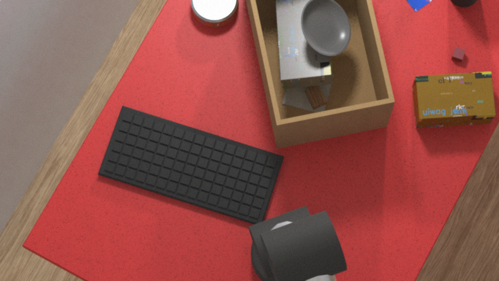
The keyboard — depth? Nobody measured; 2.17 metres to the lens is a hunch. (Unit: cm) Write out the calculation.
Actual span: about 13.0 cm
Endpoints: (180, 200), (202, 130)
Span in the image = sqrt((202 - 180)^2 + (200 - 130)^2) = 73 px
Focal length: about 1440 px
Depth = focal length * actual span / span in the image = 1440 * 13.0 / 73 = 256.4 cm
